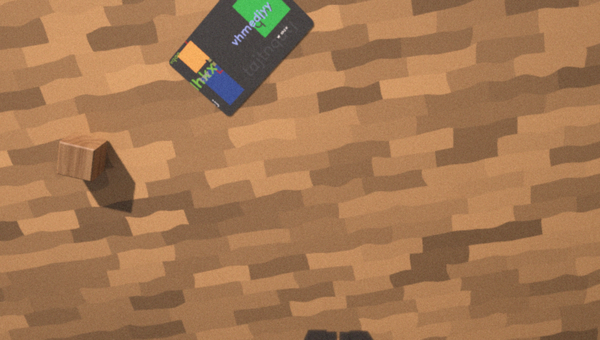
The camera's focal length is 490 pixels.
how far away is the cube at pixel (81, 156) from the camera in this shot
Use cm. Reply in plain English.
Relative to the camera, the cube at pixel (81, 156) sits at a depth of 32.7 cm.

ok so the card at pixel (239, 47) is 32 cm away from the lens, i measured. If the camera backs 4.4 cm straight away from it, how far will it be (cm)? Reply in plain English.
Going by the figure you gave, it's 36.4 cm.

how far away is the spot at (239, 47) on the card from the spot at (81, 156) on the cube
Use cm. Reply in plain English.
Taking depth into account, the spot at (81, 156) on the cube and the spot at (239, 47) on the card are 12.5 cm apart.

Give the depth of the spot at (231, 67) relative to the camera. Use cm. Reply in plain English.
The z-distance from the camera to the spot at (231, 67) is 32.4 cm.

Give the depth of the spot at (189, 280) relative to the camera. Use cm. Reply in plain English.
The spot at (189, 280) has a depth from the camera of 38.1 cm.

